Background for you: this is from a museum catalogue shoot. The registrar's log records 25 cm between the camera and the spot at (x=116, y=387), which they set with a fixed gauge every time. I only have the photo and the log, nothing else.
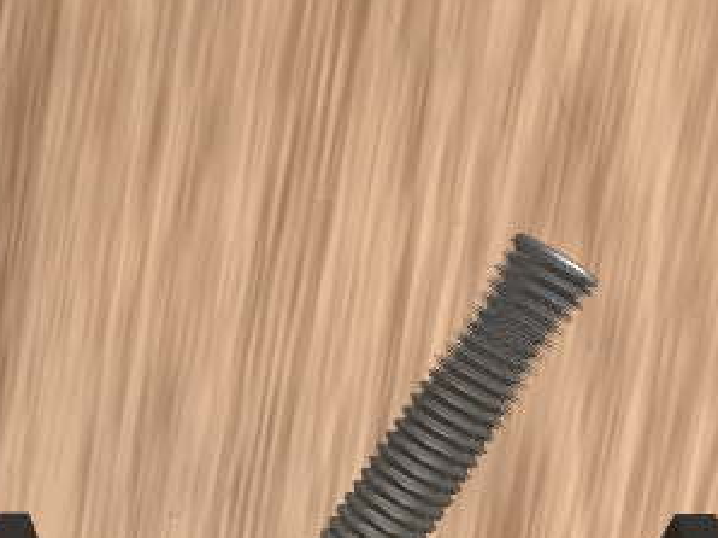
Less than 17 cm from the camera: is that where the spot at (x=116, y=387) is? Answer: Nope.
